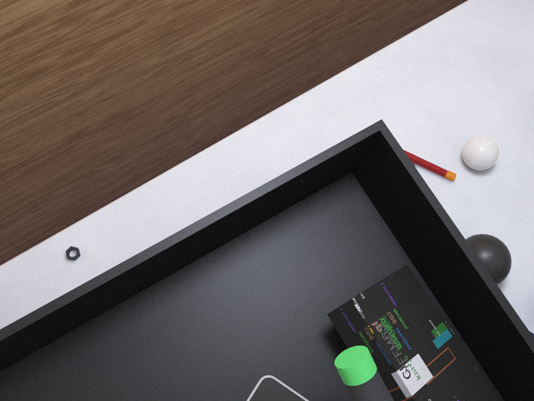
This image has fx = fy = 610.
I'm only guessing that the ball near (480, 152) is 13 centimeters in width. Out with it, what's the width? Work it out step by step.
Distance ≈ 68.4 cm
Edges: (462, 152), (499, 152)
Size in pixels = 499 - 462 = 37 px
True size = distance * size in pixels / focal length = 68.4 * 37 / 610 = 4.1 cm
